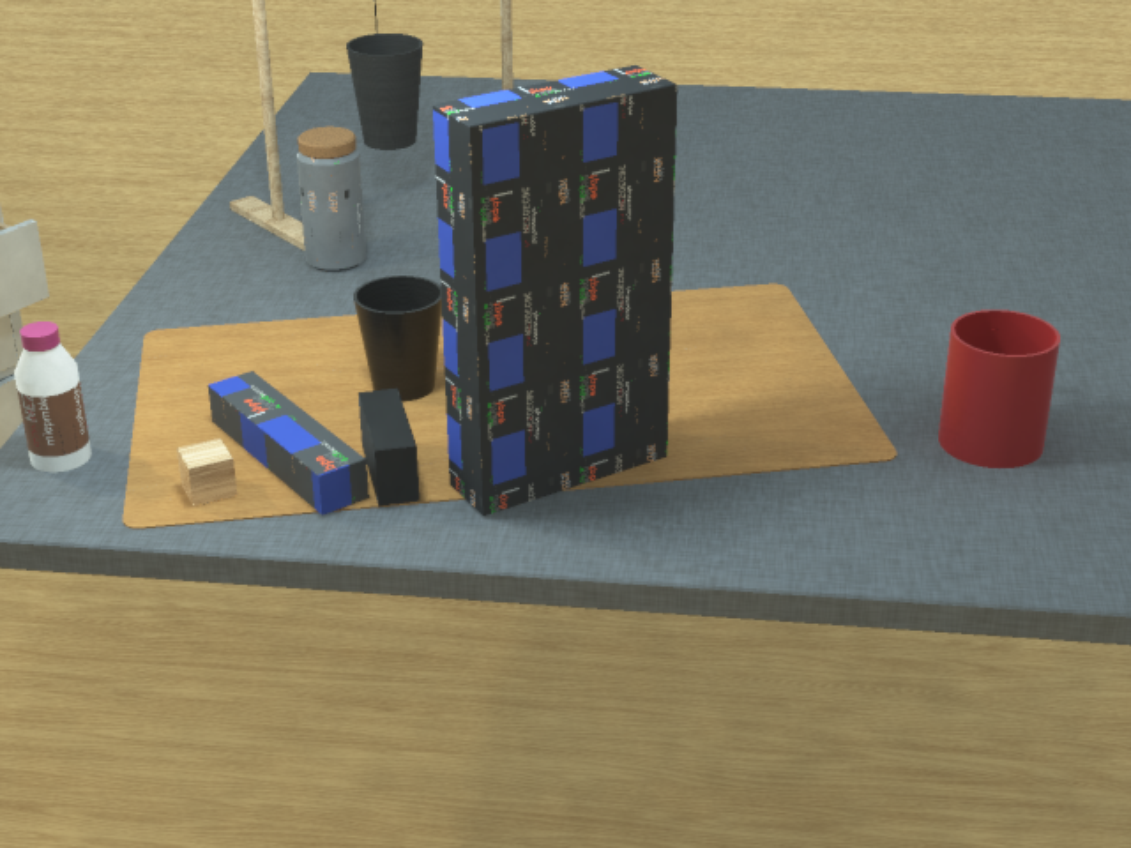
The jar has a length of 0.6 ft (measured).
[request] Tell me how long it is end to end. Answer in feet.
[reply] 0.6
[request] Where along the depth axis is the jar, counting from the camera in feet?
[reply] 7
